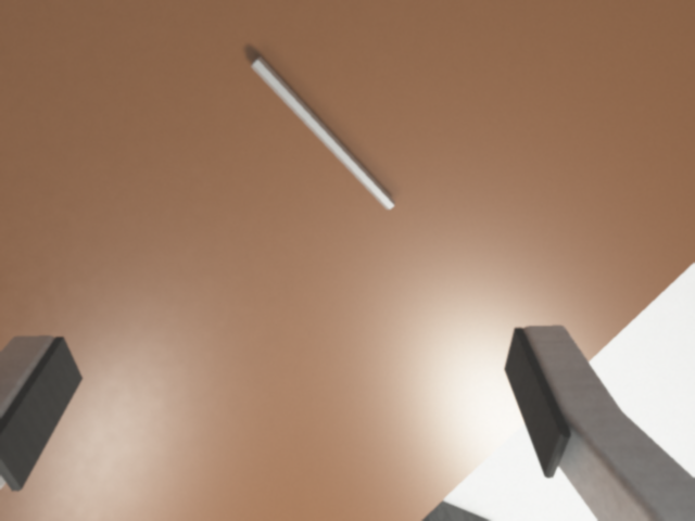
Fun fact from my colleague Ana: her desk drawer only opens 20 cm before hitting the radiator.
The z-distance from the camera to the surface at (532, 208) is 19.6 cm.
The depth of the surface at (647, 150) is 19.1 cm.
